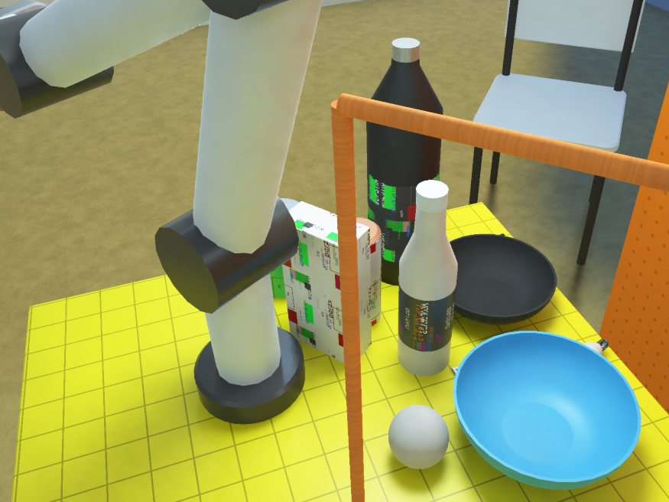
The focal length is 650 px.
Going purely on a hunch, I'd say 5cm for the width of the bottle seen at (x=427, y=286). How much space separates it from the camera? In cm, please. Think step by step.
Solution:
True span ≈ 5.7 cm
Edge pixels: (399, 277), (456, 279)
Apparent span = √((456 − 399)² + (279 − 277)²) = 57 px
Distance from the camera = focal length × true span / apparent span = 650 × 5.7 / 57 = 65.0 cm
